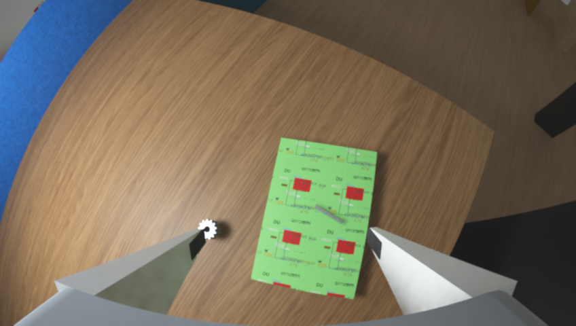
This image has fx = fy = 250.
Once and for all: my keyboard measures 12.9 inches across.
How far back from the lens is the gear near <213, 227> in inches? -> Somewhere near 13.8 inches.
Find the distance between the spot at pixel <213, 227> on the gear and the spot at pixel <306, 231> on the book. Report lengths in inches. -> I get 5.4 inches.
